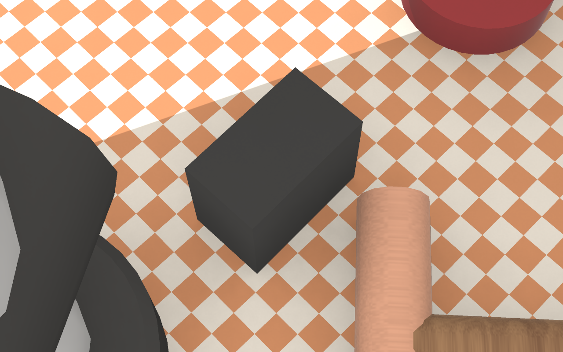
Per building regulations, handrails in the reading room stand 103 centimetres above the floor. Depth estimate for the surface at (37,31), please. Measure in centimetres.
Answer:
37 centimetres.
